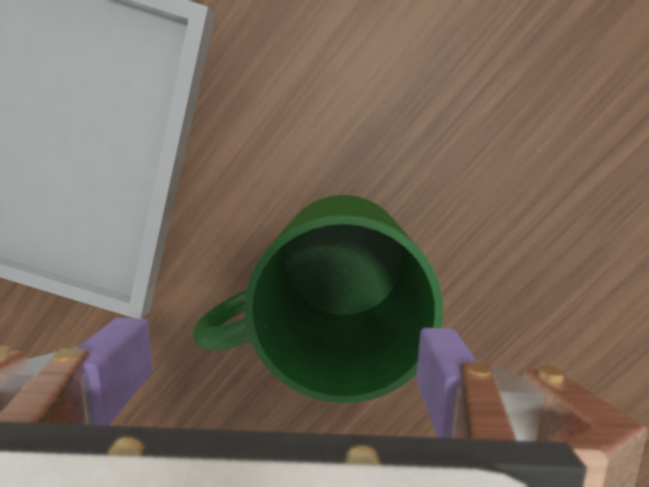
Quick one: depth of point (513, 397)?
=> around 8 centimetres
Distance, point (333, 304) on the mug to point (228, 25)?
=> around 15.9 centimetres
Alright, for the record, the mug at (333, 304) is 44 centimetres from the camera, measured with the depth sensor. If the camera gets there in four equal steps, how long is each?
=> 11 centimetres
